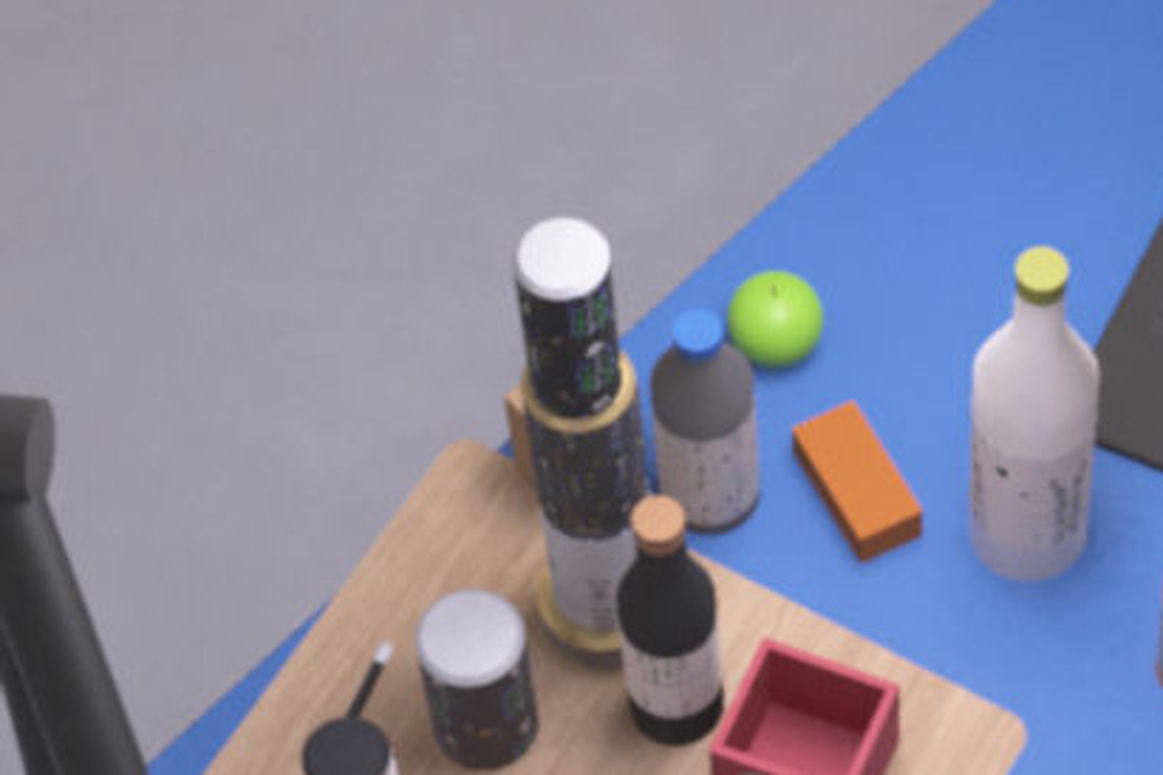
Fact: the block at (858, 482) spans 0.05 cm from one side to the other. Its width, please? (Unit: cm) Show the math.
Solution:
0.05 cm can't be right, so I'll go by the picture.
Distance ≈ 261.7 cm
Opposite edges: (825, 501), (890, 461)
Apparent size = sqrt((890 - 825)^2 + (501 - 461)^2) = 76 px
Focal length ≈ 4110 px
Physical size = distance * apparent size / focal length = 261.7 * 76 / 4110 = 4.8 cm
